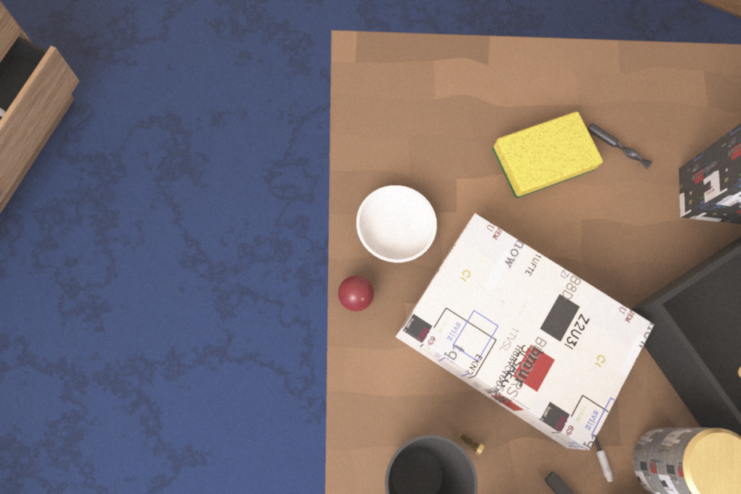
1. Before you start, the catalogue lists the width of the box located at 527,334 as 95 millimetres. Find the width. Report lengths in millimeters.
95 millimetres
